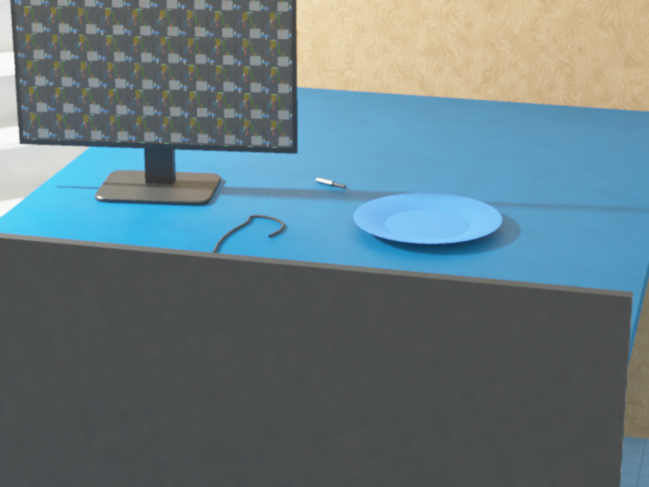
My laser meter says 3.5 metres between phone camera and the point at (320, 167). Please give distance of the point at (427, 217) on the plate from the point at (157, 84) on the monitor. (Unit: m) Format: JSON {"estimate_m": 0.57}
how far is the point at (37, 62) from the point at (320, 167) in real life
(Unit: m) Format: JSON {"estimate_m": 0.6}
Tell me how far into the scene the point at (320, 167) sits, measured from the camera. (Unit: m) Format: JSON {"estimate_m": 3.5}
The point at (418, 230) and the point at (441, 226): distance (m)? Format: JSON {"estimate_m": 0.05}
